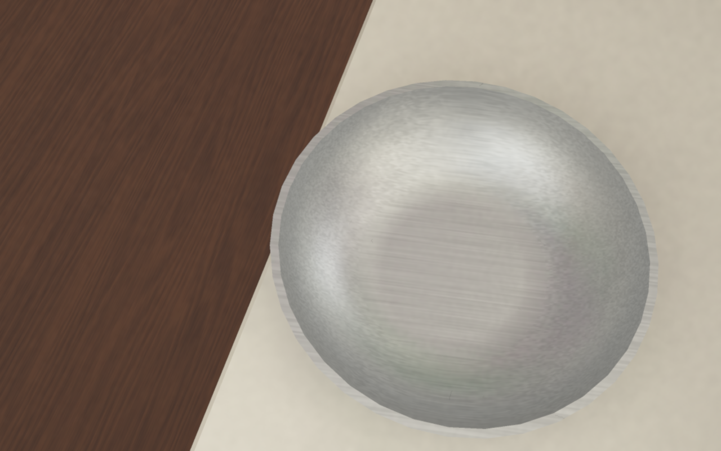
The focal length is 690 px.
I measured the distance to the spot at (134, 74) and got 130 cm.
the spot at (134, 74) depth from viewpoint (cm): 130
